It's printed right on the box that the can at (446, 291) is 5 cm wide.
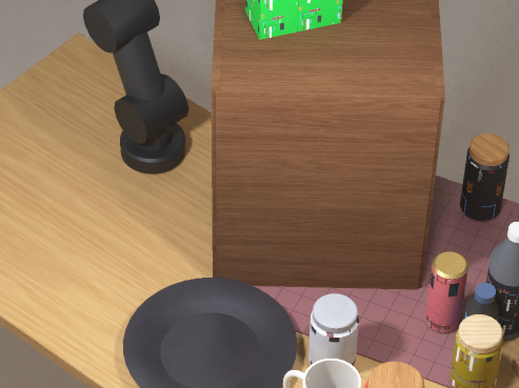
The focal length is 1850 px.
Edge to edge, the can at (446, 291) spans 5 cm.
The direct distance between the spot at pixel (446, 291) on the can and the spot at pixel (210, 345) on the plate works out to 35 cm.
